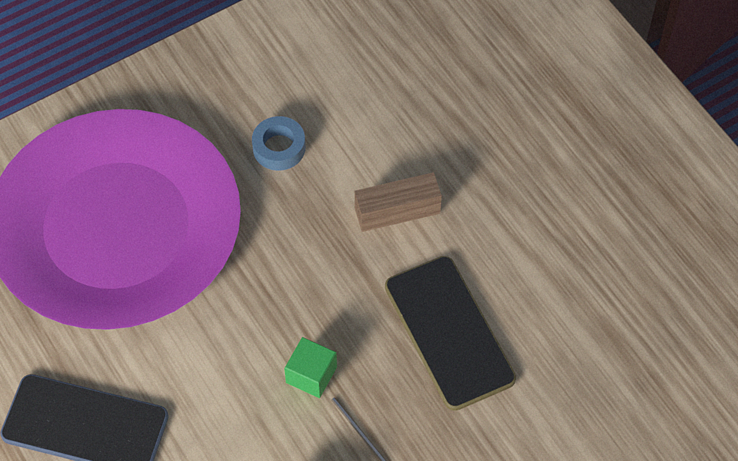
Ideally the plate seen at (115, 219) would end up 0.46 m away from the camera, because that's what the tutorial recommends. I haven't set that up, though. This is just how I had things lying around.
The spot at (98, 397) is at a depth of 1.53 m.
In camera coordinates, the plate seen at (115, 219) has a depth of 1.63 m.
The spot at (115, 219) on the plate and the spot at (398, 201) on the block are 0.29 m apart.
